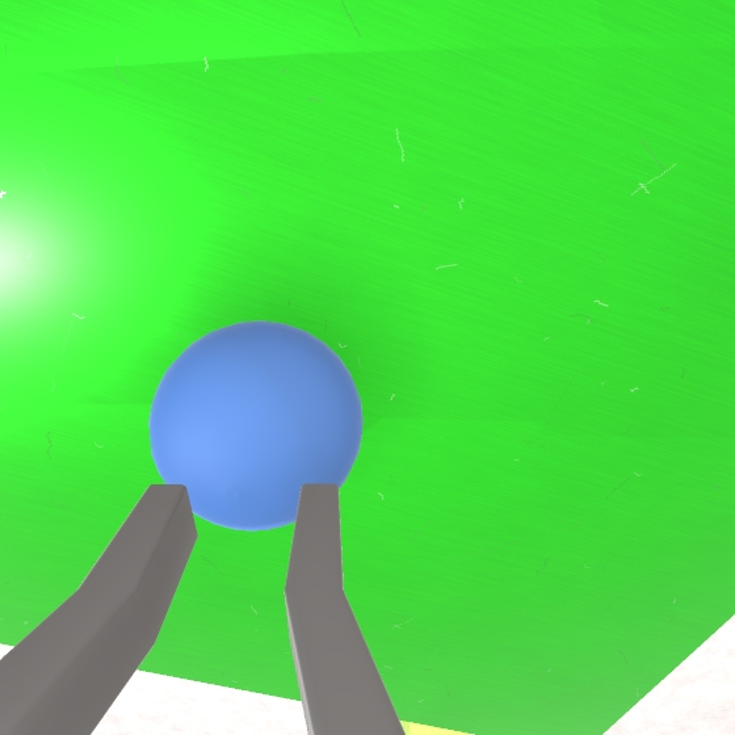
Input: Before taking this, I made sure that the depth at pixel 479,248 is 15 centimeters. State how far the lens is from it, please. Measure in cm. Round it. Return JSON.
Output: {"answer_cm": 15}
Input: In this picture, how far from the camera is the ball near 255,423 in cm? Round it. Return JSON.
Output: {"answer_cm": 11}
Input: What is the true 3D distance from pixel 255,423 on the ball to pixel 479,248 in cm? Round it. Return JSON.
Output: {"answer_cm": 9}
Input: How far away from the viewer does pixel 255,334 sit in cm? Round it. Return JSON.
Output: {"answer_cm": 13}
